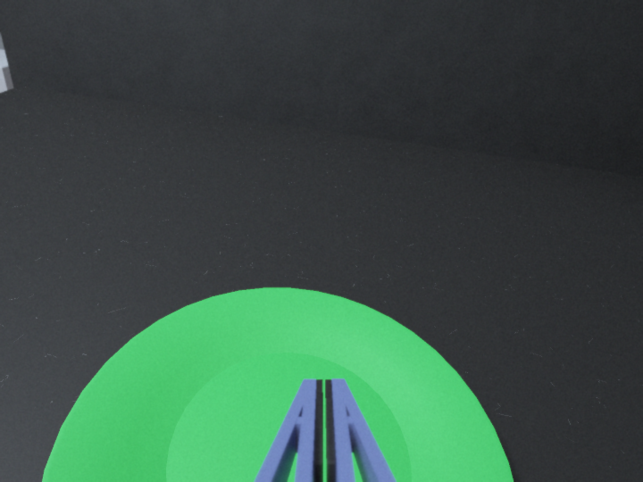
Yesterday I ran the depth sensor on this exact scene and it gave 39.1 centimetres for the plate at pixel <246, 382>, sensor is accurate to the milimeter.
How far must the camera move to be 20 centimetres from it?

It works out to 19.1 centimetres.

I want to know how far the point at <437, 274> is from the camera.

The depth is 63 centimetres.

